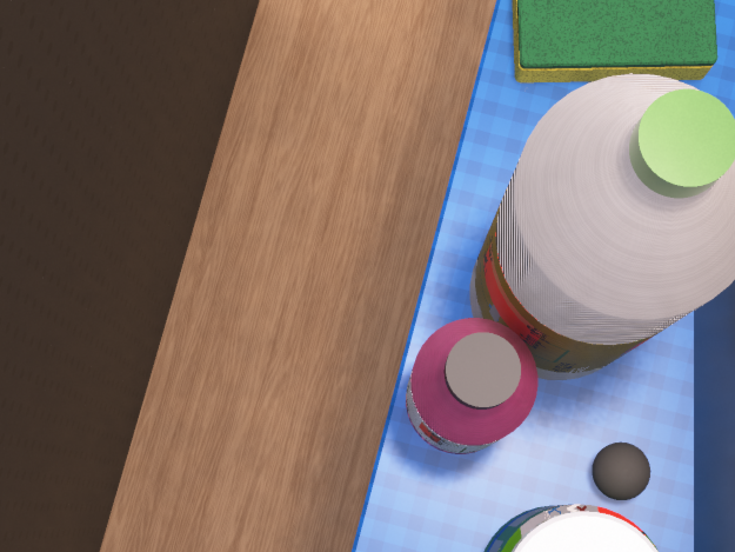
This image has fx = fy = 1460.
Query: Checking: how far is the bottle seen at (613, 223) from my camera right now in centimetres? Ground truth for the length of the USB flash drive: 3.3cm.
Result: It's about 47.3cm away.
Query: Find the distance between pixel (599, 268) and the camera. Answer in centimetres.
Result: Around 49cm.
